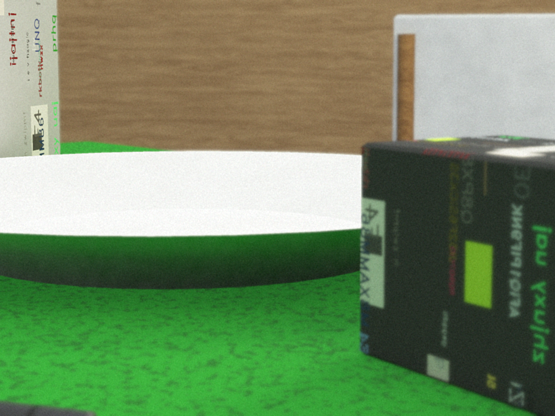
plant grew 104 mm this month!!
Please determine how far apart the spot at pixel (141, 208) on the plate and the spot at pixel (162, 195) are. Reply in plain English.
~12 mm
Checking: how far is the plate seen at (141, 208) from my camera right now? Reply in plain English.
The camera is 429 mm from the plate seen at (141, 208).
